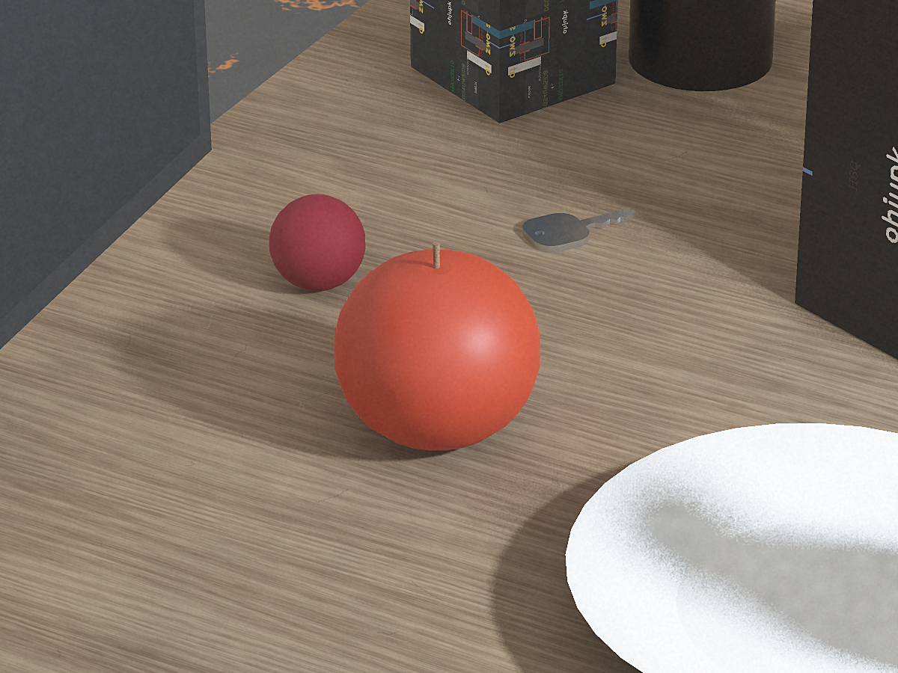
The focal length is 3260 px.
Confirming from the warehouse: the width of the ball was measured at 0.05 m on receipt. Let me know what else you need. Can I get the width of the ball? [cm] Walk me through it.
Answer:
Real size = 5.0 cm (from the question)
No estimate is needed, so the answer is 5.0 cm.
